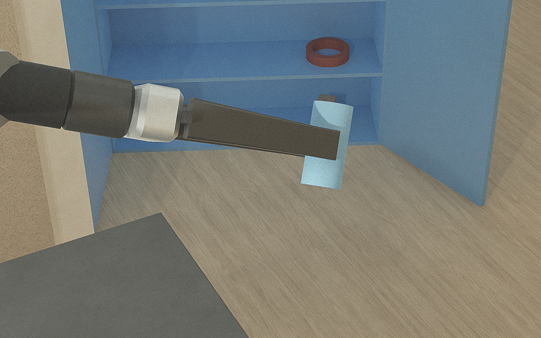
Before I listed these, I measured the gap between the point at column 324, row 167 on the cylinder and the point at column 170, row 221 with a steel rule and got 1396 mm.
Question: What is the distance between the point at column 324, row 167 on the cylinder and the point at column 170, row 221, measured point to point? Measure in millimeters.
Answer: 1396 mm

